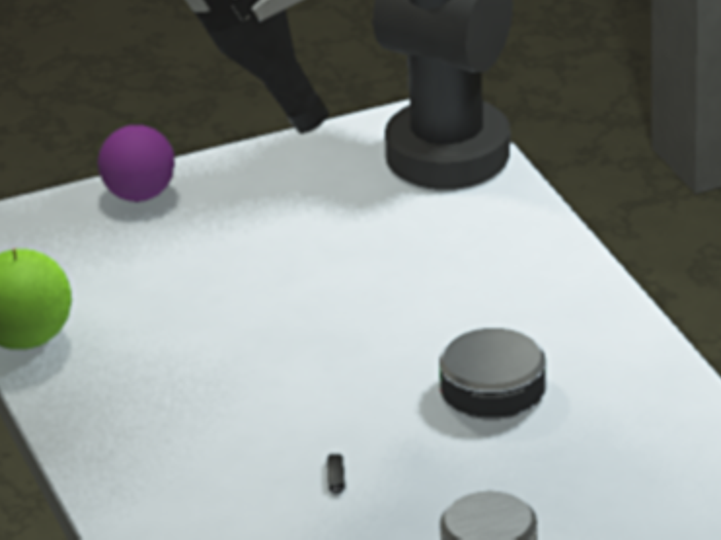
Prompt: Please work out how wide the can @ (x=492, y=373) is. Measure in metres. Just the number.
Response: 0.08

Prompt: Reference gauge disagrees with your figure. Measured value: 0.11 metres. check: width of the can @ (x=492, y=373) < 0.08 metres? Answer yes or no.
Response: no

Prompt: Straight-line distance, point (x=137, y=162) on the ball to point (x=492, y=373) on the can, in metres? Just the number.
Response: 0.57

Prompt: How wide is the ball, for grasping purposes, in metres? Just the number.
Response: 0.08

